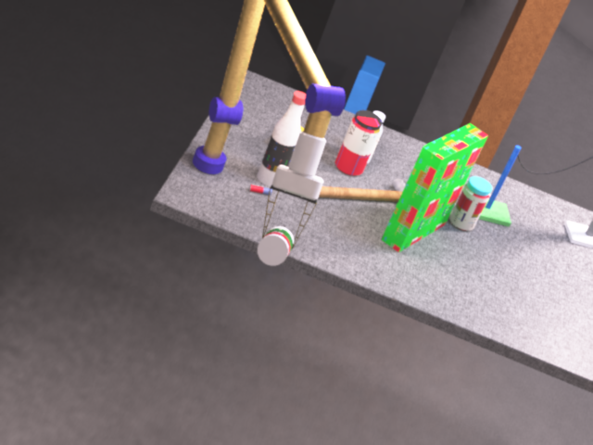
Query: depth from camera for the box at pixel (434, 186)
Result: ~2.8 metres
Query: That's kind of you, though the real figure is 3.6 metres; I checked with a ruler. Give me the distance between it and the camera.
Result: 3.6 metres
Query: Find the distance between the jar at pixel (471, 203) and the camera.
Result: ~3.8 metres
